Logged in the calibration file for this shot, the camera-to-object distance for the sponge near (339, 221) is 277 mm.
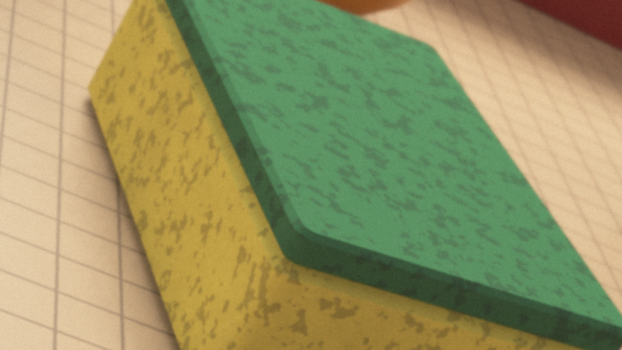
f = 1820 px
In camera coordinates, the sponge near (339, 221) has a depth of 277 mm.
